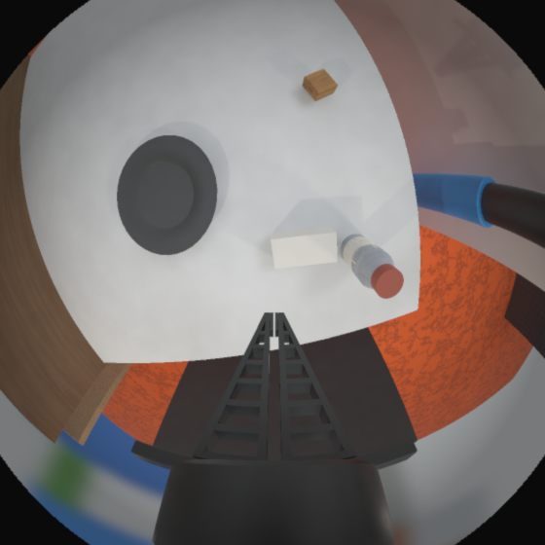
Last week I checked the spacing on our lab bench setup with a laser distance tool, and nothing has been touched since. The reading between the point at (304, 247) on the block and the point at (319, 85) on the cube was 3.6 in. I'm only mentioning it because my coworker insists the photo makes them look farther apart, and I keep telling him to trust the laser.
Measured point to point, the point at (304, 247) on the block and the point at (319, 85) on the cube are 3.6 in apart.
